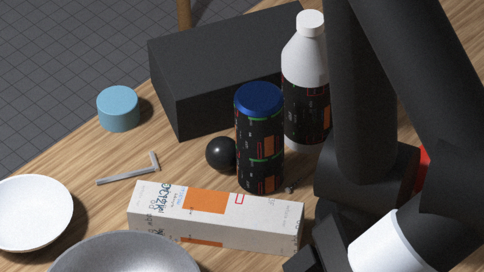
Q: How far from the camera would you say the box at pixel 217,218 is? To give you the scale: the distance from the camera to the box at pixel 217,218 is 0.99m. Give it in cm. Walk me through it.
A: Depth ≈ 99.0 cm (from the question)
There's nothing to calculate: the depth is 99.0 cm.
